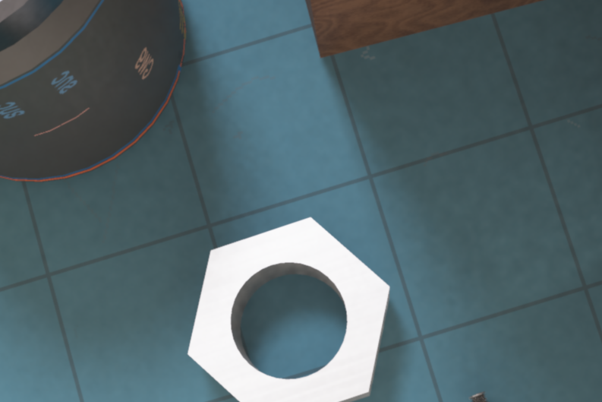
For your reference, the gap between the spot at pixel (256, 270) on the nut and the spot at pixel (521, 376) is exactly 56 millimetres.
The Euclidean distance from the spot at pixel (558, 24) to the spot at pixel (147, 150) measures 86 millimetres.
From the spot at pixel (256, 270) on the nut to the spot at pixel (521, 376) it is 56 millimetres.
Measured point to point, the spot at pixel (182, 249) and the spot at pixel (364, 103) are 46 millimetres apart.
